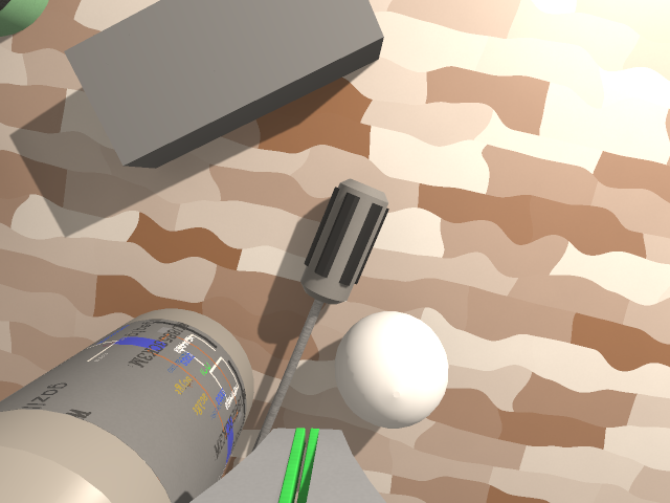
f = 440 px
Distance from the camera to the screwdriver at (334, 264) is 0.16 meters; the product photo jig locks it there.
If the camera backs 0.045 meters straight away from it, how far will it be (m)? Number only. 0.205
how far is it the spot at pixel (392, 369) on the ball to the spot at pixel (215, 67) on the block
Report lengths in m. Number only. 0.116
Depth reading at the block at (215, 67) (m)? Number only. 0.146
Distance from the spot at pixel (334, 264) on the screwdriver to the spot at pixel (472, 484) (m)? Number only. 0.121
